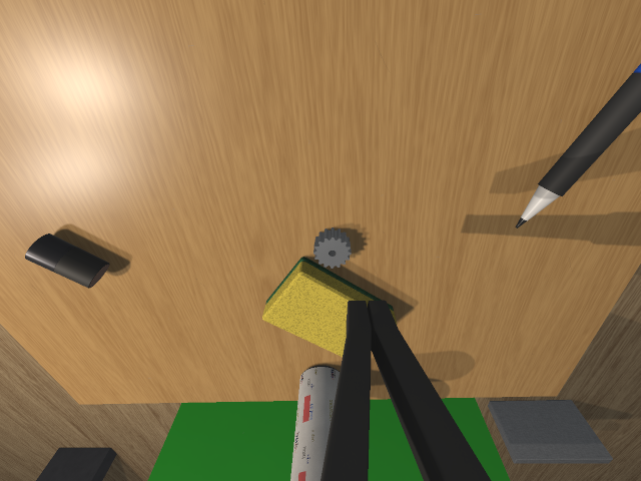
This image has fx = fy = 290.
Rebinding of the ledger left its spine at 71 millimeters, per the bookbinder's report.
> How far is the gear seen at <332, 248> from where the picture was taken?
230 millimeters.
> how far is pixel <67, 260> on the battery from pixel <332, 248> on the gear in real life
220 millimeters.
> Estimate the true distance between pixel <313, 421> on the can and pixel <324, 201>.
216 millimeters.
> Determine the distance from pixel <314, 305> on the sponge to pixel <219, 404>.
561 millimeters.
